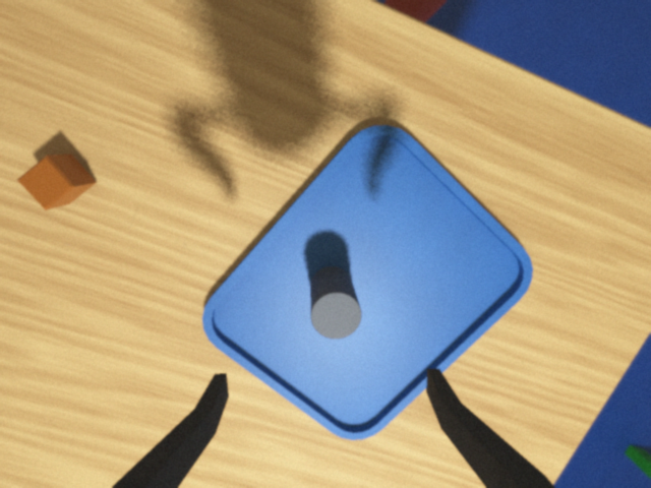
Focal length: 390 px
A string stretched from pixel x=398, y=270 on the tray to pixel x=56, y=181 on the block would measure 24.4 cm.
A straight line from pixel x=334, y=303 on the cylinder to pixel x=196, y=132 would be 15.4 cm long.
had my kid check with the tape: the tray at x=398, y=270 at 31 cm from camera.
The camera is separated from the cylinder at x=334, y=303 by 25.5 cm.
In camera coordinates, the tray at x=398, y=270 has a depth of 31 cm.
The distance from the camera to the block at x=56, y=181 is 25.6 cm.
